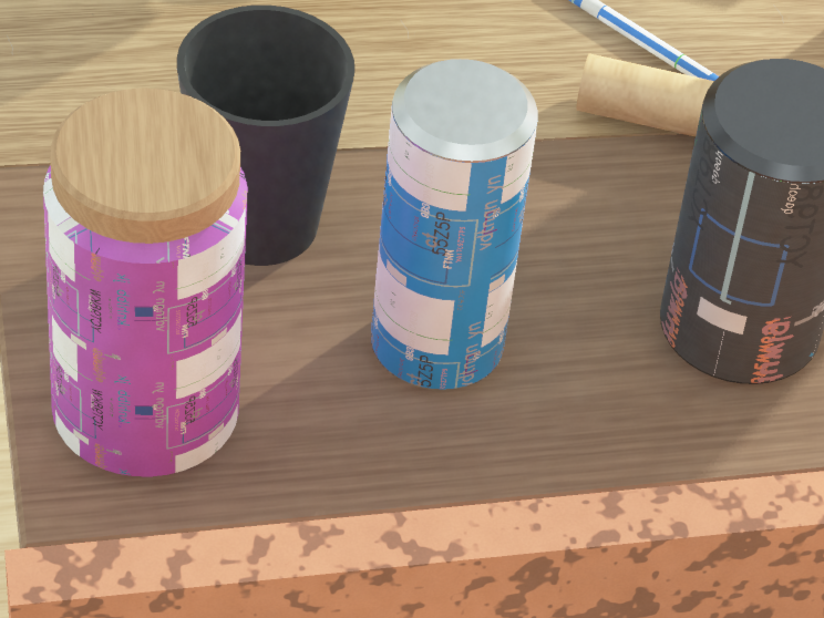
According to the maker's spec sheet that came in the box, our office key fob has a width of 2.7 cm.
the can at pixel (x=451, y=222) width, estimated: 5 cm.
